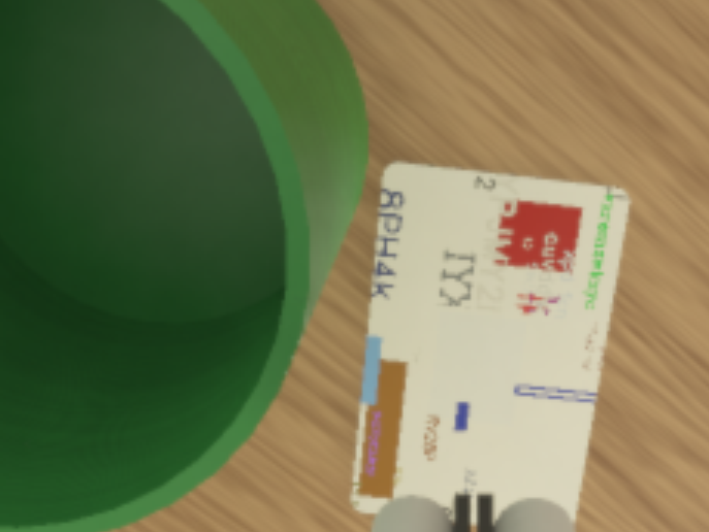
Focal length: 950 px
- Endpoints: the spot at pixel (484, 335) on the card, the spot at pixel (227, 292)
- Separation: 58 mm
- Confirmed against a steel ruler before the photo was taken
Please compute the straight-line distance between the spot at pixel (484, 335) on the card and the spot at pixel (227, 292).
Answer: In the real scene, the spot at pixel (484, 335) on the card and the spot at pixel (227, 292) are separated by 58 mm, point to point.
